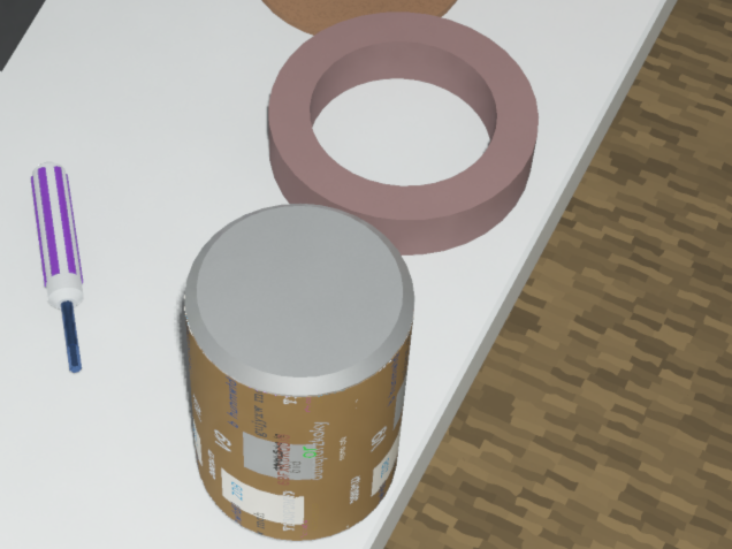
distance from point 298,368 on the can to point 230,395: 2.7 centimeters
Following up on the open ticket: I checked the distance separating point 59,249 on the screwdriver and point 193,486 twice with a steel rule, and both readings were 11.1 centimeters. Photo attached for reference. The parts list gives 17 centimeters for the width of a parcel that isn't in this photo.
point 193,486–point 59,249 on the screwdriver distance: 11.1 centimeters
